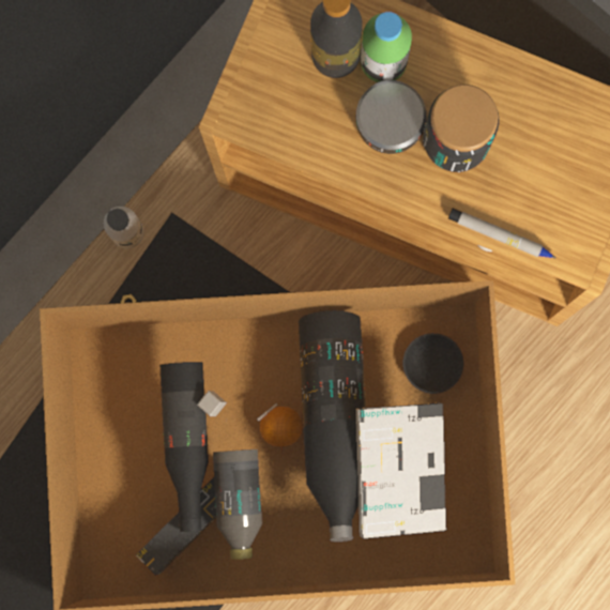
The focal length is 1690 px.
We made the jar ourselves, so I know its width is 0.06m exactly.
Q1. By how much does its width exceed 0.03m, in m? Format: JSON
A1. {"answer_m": 0.03}

